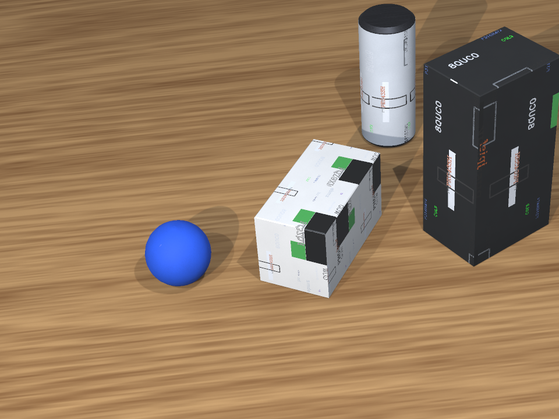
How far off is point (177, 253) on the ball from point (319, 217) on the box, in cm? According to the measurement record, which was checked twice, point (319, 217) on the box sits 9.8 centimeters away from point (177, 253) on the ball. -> 9.8
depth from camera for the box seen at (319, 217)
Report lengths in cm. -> 82.5
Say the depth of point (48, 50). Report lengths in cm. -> 113.8
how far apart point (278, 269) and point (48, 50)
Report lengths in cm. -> 40.1
